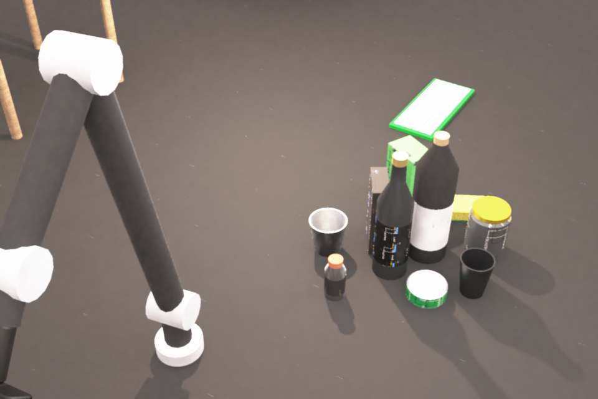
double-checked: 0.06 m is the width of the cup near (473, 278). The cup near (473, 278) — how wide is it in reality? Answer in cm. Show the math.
True span ≈ 6.0 cm (from the question)
Answer: 6.0 cm
